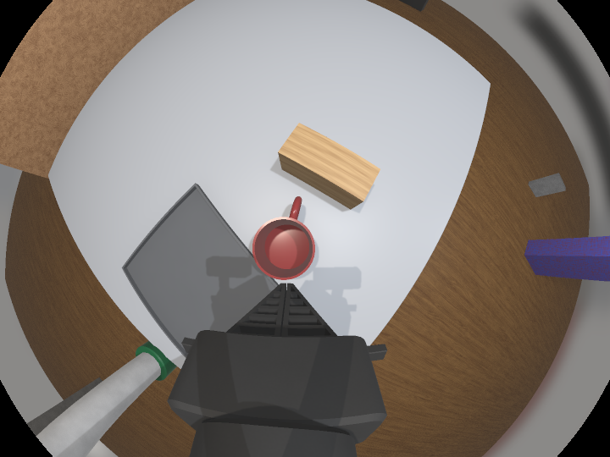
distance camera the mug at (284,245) 13.6 inches
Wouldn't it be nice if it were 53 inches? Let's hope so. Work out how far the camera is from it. 13.6 inches
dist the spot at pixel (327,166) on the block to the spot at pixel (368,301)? 9.4 inches
